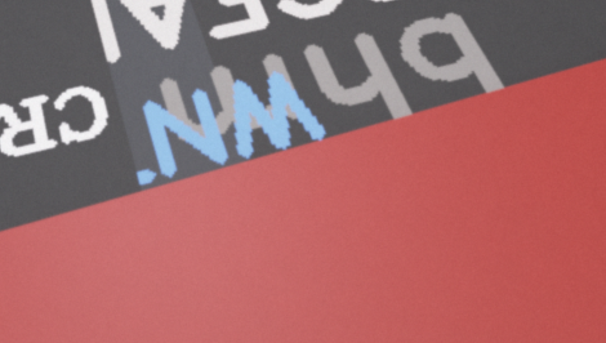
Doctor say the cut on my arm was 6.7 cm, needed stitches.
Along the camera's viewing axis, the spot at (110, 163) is 12.7 cm out.
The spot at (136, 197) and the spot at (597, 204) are 7.9 cm apart.
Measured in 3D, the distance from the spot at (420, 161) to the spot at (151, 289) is 5.3 cm.
